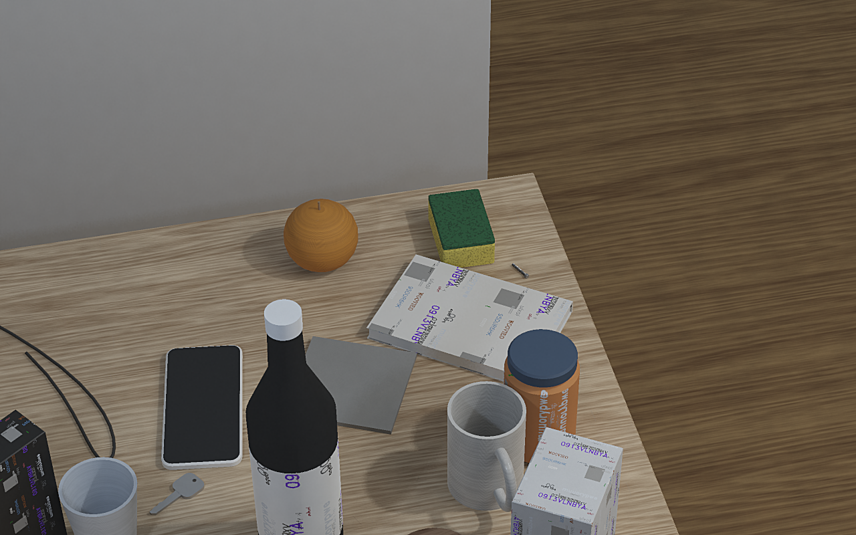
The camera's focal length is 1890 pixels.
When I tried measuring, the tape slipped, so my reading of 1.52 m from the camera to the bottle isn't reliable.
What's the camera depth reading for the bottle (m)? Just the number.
1.56

